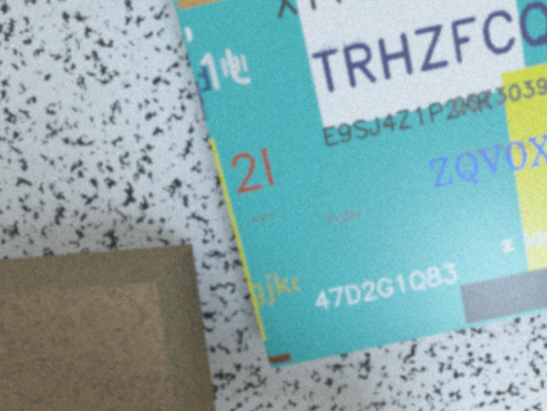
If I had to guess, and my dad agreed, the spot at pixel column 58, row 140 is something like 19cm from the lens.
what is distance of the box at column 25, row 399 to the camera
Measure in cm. 13.1cm
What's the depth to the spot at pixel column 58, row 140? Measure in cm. 15.9cm
